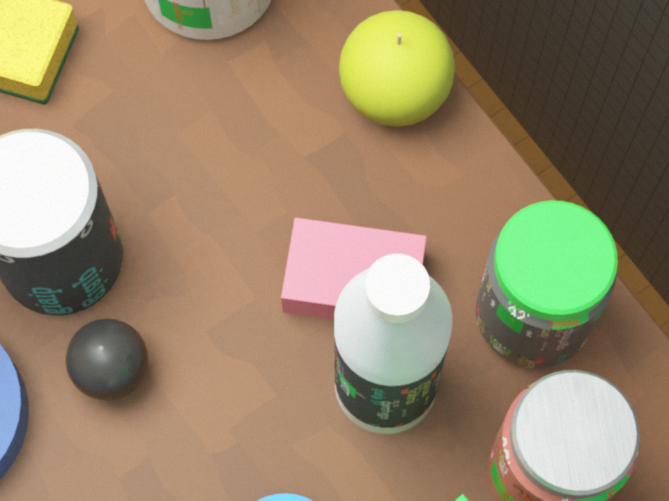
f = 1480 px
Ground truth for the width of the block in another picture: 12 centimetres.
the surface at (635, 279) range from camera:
177.6 centimetres.
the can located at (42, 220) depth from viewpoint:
77.7 centimetres.
